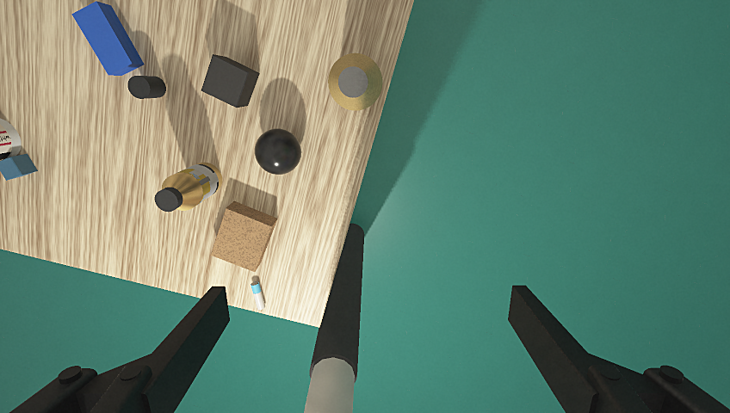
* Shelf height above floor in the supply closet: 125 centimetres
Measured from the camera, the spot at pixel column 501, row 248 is 130 centimetres away.
